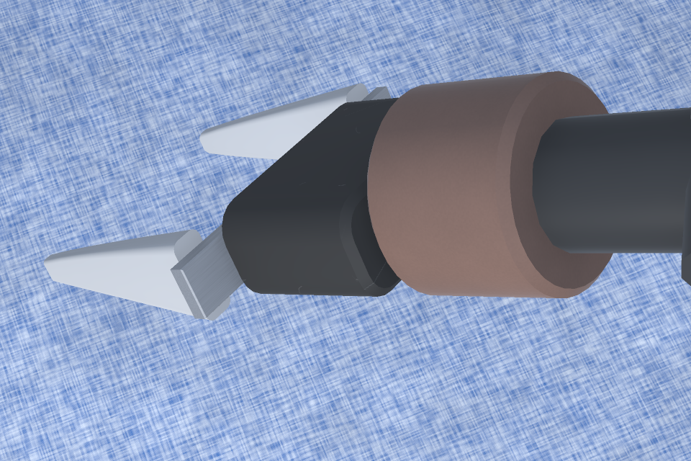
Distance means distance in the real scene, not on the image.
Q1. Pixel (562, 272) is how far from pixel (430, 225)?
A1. 4.2cm

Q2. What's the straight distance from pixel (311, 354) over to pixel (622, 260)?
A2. 20.1cm

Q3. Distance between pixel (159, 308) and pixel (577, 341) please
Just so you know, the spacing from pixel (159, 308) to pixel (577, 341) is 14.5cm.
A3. 14.5cm

